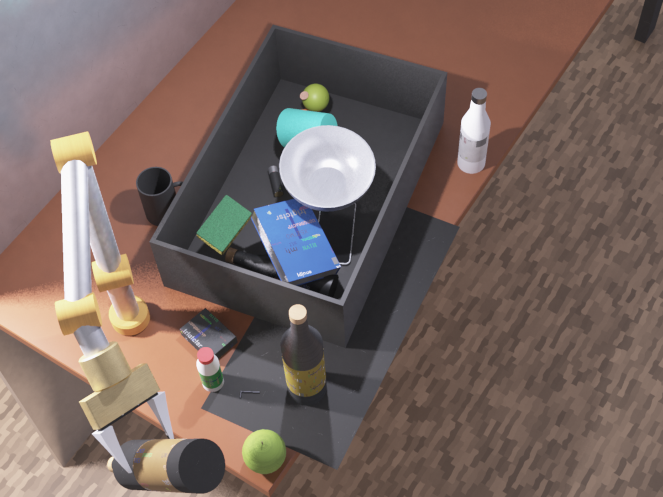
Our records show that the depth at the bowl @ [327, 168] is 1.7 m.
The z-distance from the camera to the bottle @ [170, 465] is 1.33 m.
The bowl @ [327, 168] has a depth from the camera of 1.7 m.
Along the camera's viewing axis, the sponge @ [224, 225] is 1.62 m out.
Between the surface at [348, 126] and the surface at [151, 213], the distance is 0.36 m.
